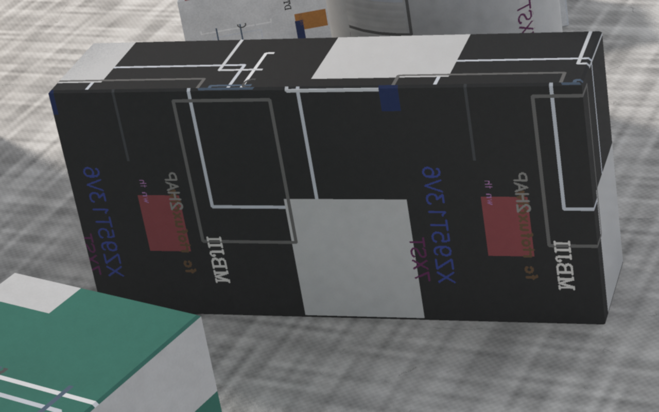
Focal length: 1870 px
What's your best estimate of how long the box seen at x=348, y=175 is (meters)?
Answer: My estimate is 0.186 m.
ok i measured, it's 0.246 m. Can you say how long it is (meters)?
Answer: Using the given value, 0.246 m.
